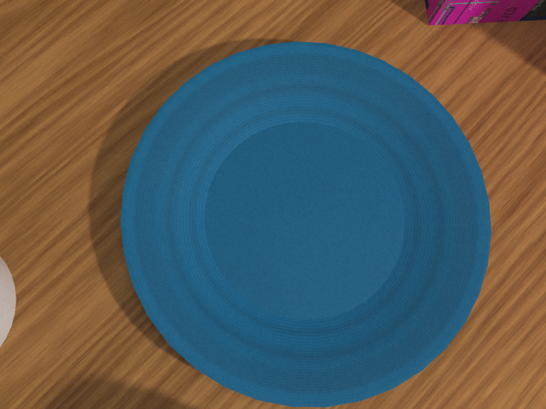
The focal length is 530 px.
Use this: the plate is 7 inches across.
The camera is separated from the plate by 11 inches.
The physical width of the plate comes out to 7 inches.
